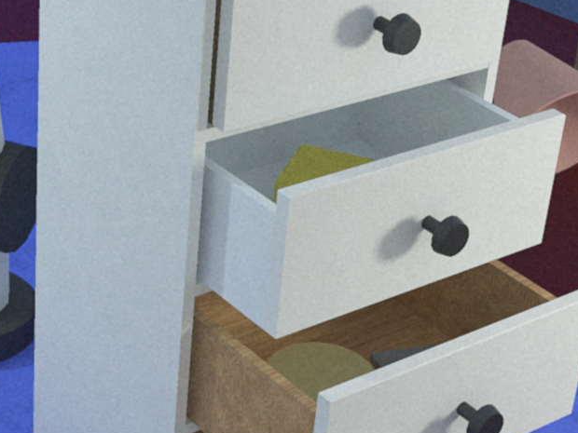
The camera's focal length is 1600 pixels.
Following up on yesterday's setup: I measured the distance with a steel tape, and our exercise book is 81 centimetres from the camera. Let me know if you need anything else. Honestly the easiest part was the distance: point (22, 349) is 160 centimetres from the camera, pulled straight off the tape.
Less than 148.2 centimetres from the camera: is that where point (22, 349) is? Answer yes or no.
no

